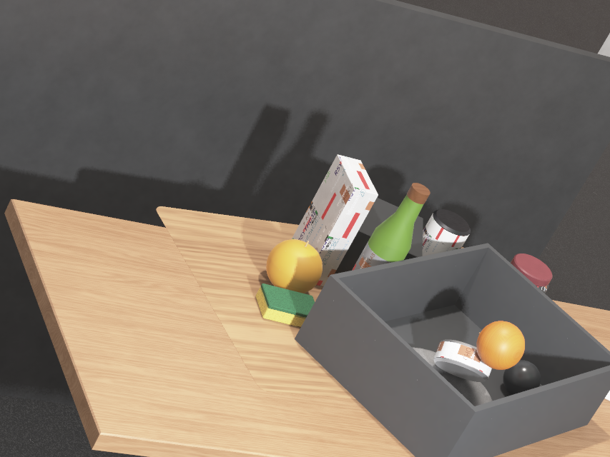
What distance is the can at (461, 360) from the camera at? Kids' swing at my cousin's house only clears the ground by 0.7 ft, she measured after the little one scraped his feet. 10.2 ft
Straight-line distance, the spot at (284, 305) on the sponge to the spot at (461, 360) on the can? 0.9 ft
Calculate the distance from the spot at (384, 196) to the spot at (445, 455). 2.9 ft
